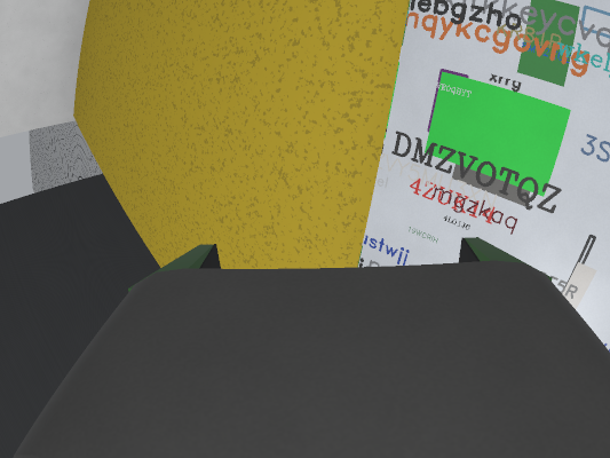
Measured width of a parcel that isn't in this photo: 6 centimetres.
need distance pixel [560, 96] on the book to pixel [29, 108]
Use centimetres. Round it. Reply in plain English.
~61 centimetres
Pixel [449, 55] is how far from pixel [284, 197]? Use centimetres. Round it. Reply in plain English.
My estimate is 14 centimetres.
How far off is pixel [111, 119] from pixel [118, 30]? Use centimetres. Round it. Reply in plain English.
Approximately 11 centimetres.
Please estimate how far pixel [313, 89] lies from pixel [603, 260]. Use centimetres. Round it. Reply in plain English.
Roughly 18 centimetres.
